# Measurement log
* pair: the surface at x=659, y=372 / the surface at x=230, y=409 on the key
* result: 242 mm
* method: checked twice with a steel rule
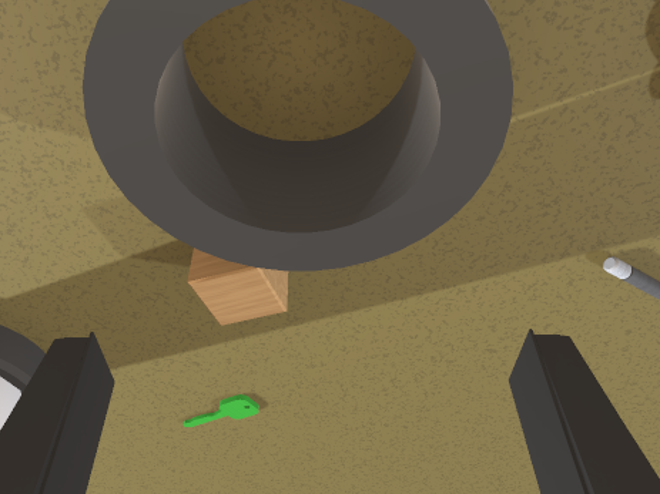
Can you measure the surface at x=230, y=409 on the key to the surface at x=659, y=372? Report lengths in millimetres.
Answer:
It's 242 mm, as stated.
